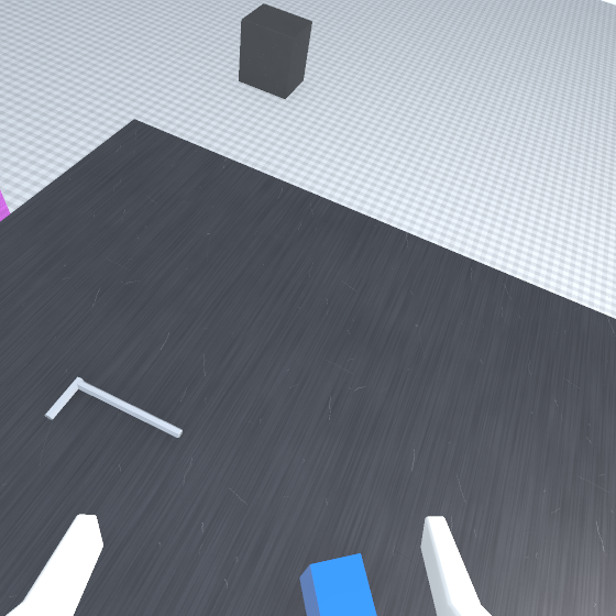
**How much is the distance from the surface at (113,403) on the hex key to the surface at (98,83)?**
217 centimetres.

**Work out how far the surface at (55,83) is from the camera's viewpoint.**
200.5 centimetres.

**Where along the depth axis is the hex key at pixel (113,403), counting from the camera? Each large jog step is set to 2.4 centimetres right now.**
26.1 centimetres.

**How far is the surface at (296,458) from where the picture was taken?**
26.2 centimetres.

